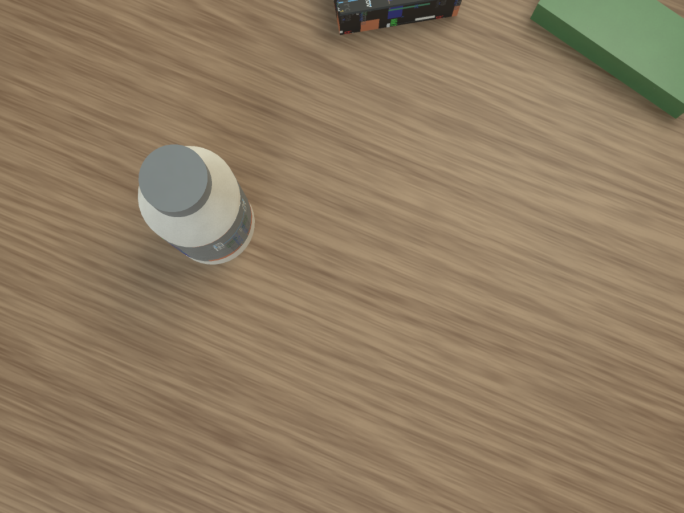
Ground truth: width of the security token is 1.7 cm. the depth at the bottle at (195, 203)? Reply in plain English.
The bottle at (195, 203) sits about 38.6 cm away.
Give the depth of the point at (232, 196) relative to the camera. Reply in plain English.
Looks like 41.9 cm.
